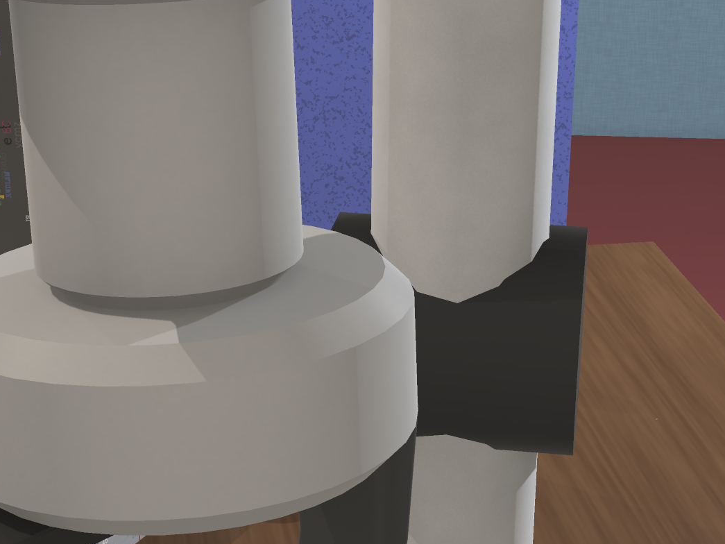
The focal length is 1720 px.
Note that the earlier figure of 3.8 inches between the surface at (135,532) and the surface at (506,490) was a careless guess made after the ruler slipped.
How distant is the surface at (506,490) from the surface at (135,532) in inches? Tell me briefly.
About 19.4 inches apart.
